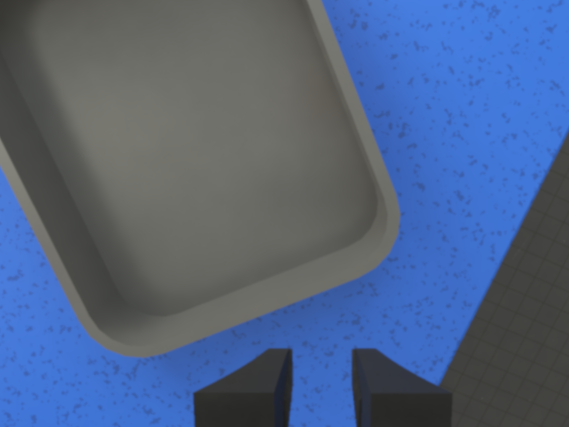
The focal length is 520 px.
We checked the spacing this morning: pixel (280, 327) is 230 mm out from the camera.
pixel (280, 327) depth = 230 mm
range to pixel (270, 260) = 221 mm
